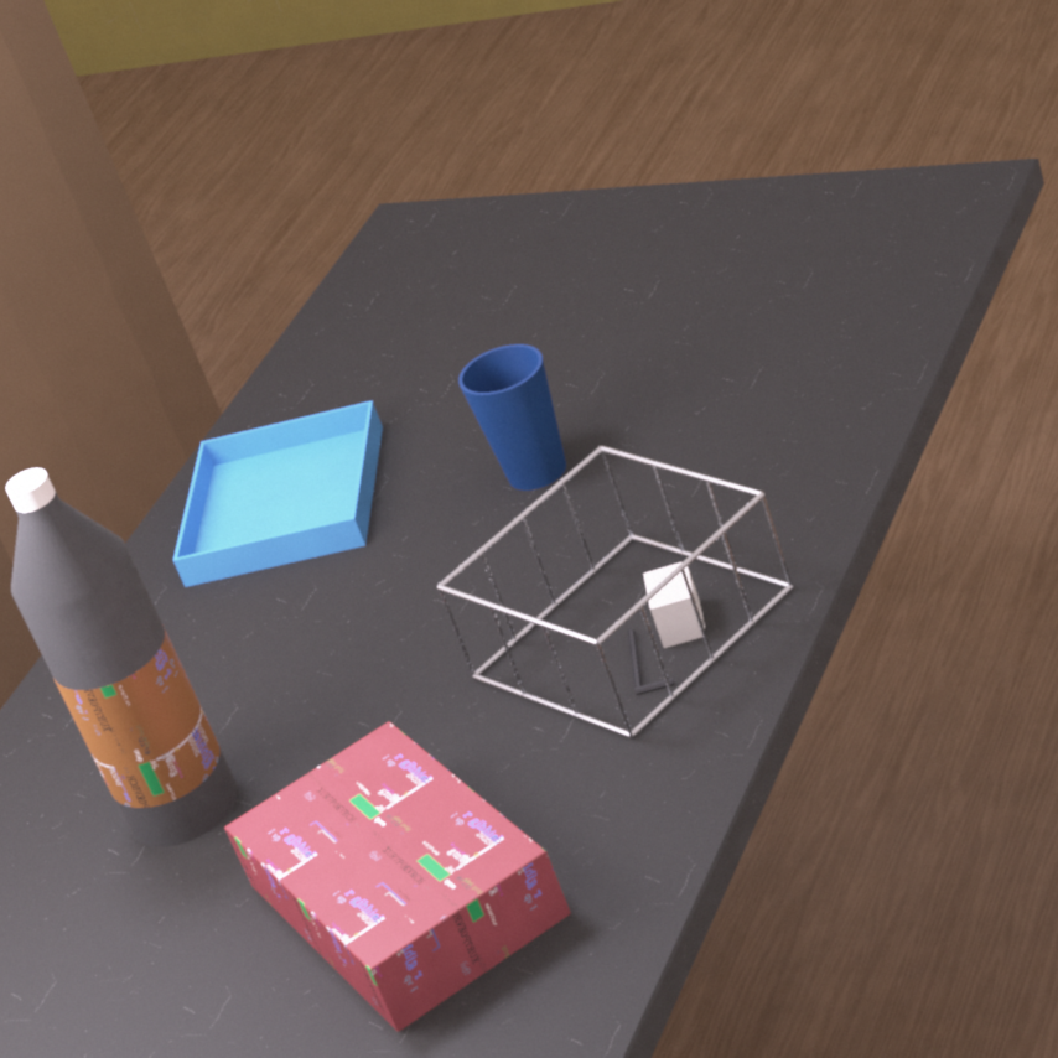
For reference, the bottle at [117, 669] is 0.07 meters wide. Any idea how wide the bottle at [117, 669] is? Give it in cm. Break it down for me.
True size ≈ 7.0 cm (as stated)
So the width is 7.0 cm.
